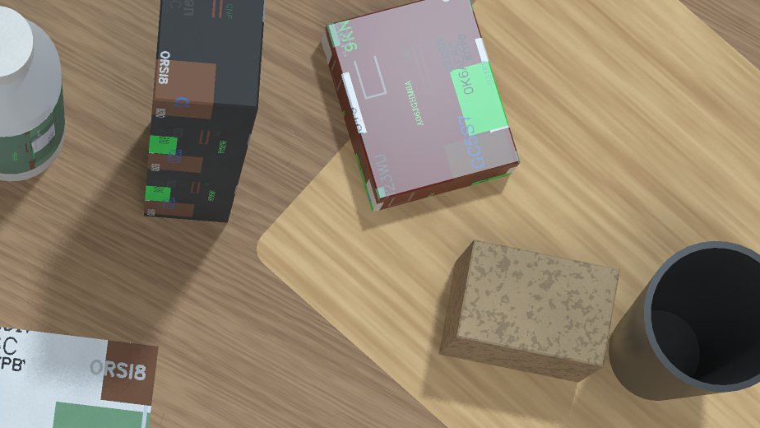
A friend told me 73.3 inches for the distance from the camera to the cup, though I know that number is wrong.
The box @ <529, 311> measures 3 inches across.
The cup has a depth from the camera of 39.8 inches.
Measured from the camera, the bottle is 35.1 inches away.
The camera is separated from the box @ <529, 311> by 37.8 inches.
